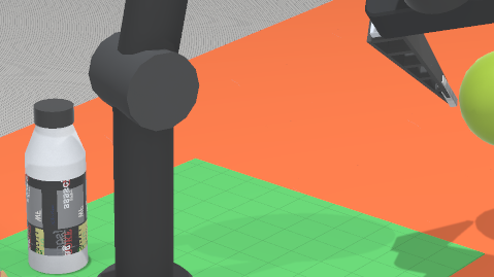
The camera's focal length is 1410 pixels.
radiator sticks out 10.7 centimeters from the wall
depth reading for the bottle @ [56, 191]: 104.5 centimeters
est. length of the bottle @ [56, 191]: 13.3 centimeters
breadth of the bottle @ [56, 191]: 4.5 centimeters
